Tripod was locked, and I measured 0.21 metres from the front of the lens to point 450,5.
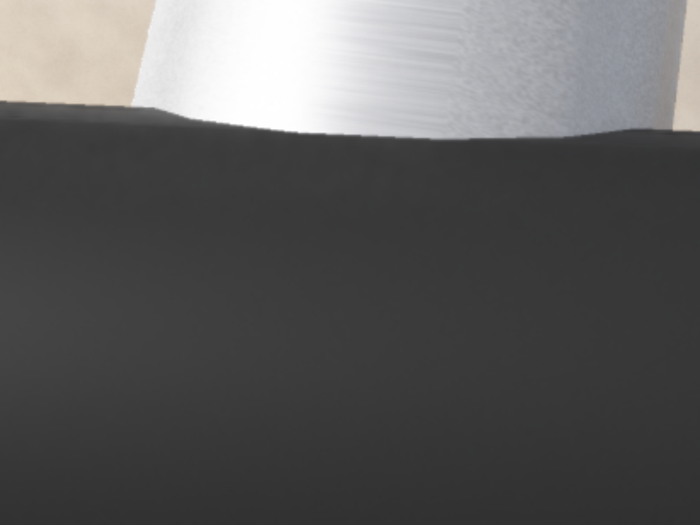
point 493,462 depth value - 0.18 metres.
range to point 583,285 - 0.19 metres.
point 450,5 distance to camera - 0.21 metres.
